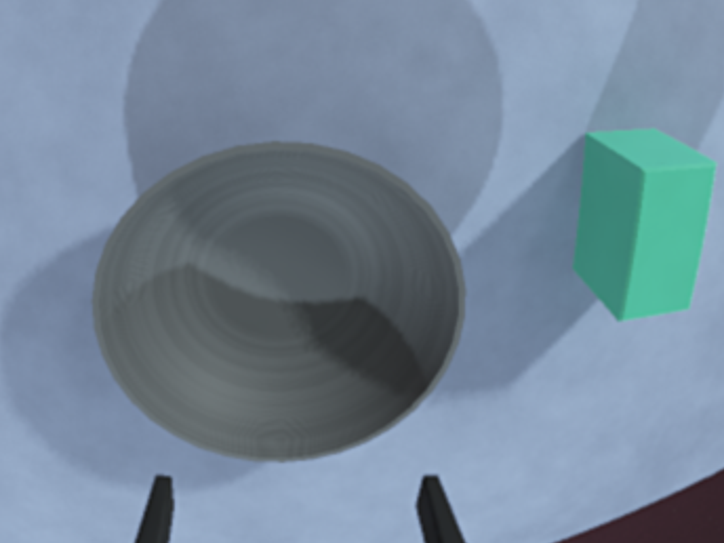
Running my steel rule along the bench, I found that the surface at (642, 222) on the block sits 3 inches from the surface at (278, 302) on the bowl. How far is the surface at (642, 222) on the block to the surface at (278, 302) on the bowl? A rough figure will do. 3 inches.
